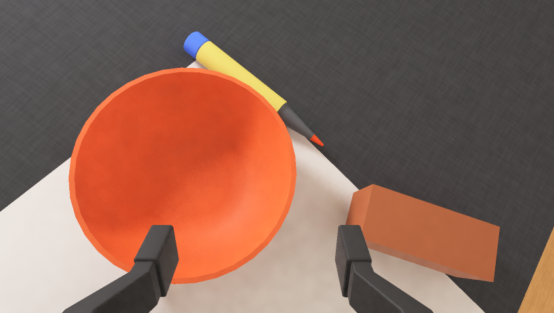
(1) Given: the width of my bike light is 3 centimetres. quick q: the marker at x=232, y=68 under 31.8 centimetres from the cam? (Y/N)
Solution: Y.
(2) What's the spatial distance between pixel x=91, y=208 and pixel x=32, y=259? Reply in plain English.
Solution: The straight-line distance between pixel x=91, y=208 and pixel x=32, y=259 is 5.9 centimetres.
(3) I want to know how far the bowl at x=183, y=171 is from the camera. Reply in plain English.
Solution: The distance from the camera to the bowl at x=183, y=171 is 23.6 centimetres.
